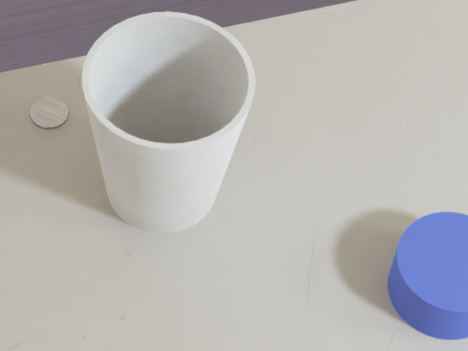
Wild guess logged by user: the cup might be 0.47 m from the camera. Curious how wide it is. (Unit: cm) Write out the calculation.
Depth ≈ 65.3 cm
Endpoints: (83, 90), (234, 147)
Apparent span = √((234 − 83)² + (147 − 90)²) = 161 px
Focal length ≈ 1480 px
True span = depth × apparent span ÷ focal length = 65.3 × 161 ÷ 1480 = 7.1 cm
